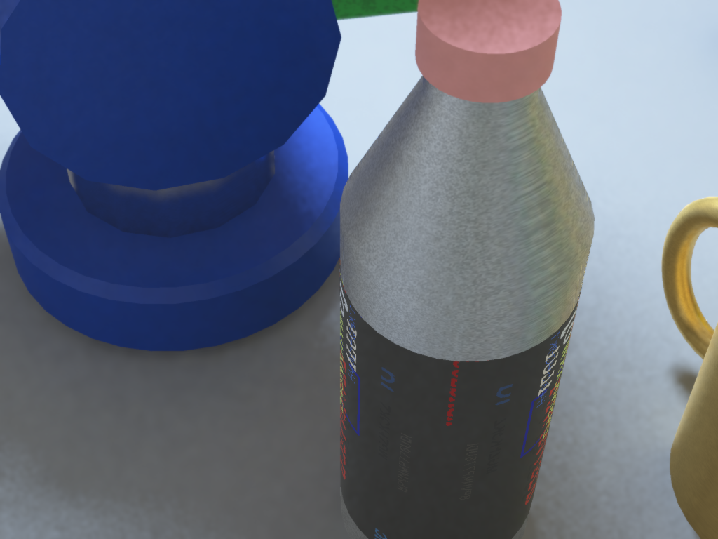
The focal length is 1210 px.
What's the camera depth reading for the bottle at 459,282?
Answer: 10.9 inches.
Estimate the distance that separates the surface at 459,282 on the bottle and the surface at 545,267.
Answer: 0.8 inches.
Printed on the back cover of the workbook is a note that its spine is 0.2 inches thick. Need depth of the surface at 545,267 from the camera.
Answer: 11 inches.
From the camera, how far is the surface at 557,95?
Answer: 21.3 inches.
